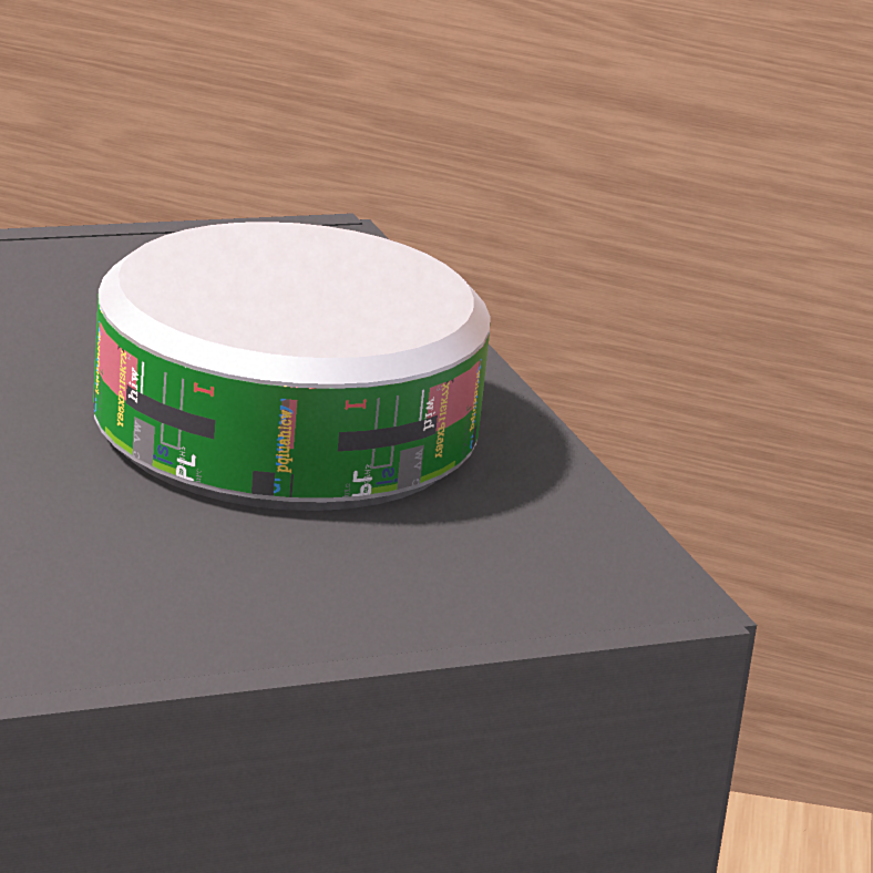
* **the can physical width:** 8.3 cm
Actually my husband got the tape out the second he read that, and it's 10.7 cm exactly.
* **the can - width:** 10.7 cm
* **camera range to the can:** 72.7 cm
